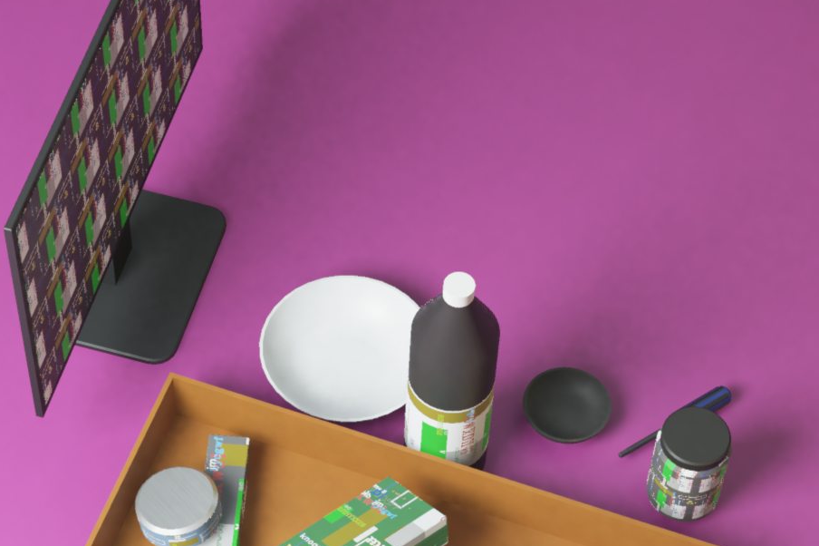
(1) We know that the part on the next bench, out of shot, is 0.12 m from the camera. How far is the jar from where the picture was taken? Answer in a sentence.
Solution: In camera coordinates, the jar has a depth of 2.44 m.
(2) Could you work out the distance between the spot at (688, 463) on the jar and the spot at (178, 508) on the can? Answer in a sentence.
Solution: In the real scene, the spot at (688, 463) on the jar and the spot at (178, 508) on the can are separated by 0.51 m, point to point.
